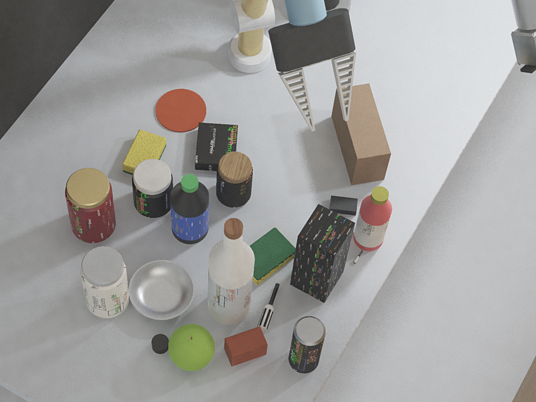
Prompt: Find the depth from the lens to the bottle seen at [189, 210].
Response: 2.14 m or so.

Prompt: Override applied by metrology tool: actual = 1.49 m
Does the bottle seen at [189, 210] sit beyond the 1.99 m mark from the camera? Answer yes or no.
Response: no

